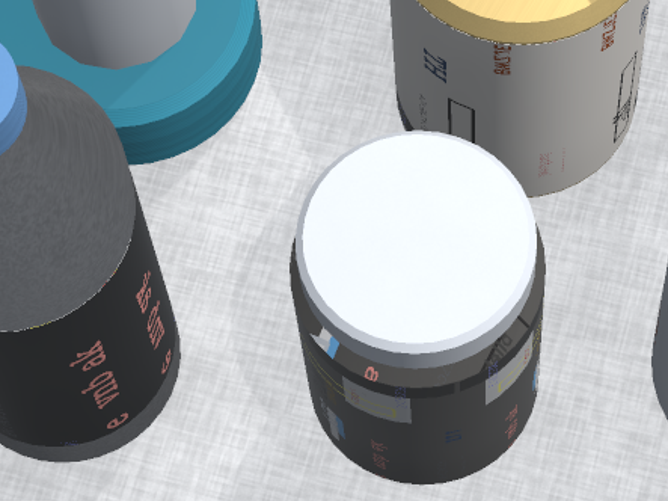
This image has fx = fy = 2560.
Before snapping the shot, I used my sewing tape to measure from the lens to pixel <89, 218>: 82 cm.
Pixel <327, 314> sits 84 cm from the camera.
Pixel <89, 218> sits 82 cm from the camera.
